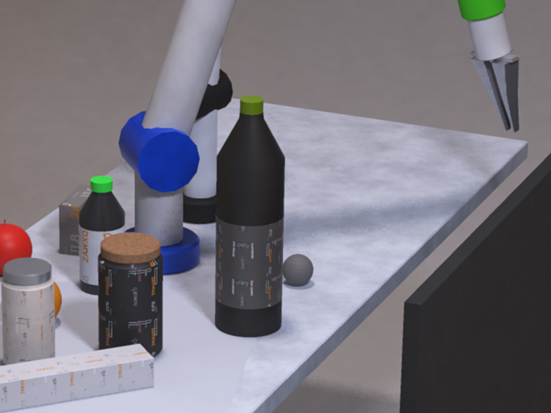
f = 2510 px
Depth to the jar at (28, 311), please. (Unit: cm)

313 centimetres.

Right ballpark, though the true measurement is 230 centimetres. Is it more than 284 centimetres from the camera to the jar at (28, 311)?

No.

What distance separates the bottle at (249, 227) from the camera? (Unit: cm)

236 centimetres.

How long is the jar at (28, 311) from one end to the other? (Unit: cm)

9 centimetres.

